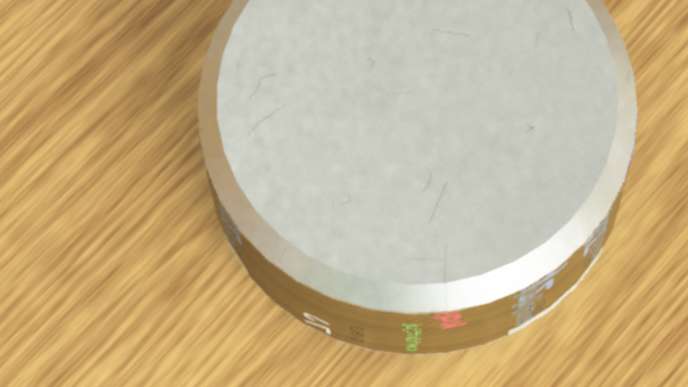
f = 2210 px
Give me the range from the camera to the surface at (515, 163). 41.7 centimeters
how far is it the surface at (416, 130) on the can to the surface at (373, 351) 4.7 centimeters
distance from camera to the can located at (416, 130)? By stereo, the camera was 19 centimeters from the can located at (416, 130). 19 centimeters
